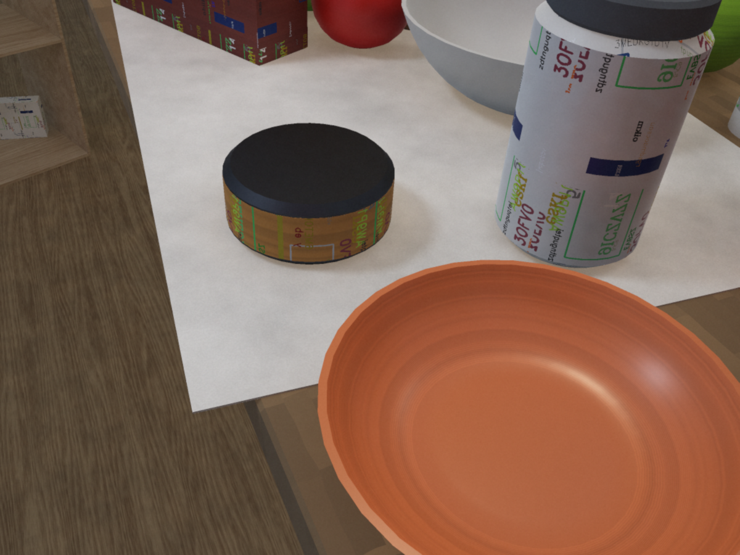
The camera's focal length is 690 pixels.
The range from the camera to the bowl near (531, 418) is 26 cm.
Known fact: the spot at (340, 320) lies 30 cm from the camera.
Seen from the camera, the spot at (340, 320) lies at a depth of 30 cm.
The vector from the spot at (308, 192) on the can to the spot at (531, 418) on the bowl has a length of 14 cm.
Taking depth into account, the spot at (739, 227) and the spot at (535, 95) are 16 cm apart.
